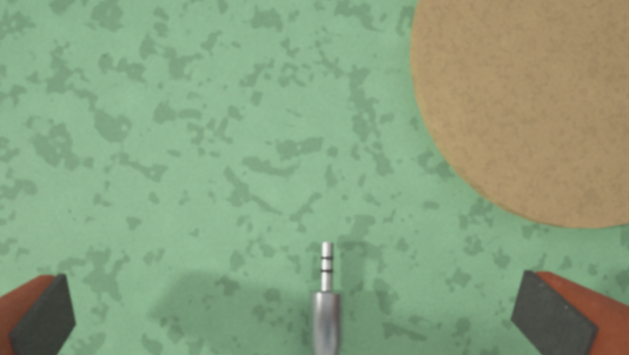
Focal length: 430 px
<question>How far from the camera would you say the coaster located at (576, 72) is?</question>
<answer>About 14.1 cm.</answer>
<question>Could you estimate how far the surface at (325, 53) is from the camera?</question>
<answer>About 13.1 cm.</answer>
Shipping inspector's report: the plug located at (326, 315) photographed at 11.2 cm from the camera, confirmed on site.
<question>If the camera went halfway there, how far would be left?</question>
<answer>5.6 cm.</answer>
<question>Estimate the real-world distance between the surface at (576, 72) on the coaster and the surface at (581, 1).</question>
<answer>About 2.2 cm.</answer>
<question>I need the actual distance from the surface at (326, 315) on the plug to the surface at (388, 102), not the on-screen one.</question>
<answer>About 6.5 cm.</answer>
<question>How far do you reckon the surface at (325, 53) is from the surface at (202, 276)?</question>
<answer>About 7.4 cm.</answer>
